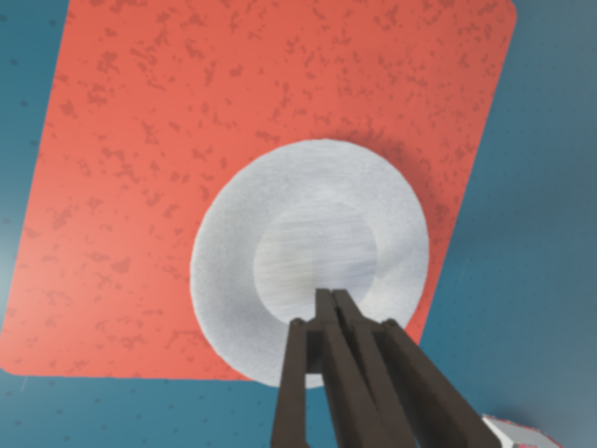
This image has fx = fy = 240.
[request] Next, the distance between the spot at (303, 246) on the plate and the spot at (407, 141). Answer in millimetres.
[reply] 113 mm
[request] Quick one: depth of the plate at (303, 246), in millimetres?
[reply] 165 mm
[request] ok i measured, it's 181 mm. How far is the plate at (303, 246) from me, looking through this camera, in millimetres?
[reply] 181 mm
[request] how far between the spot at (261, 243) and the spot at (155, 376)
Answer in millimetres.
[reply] 117 mm
